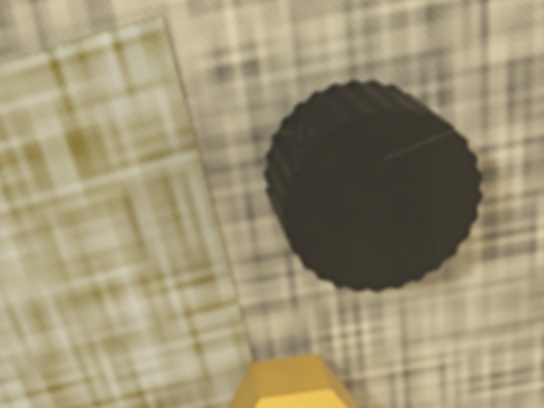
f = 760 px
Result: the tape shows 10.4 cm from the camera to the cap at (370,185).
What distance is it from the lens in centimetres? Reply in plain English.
No need to estimate: it's 10.4 cm.
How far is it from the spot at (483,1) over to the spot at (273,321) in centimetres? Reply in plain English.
5.7 cm
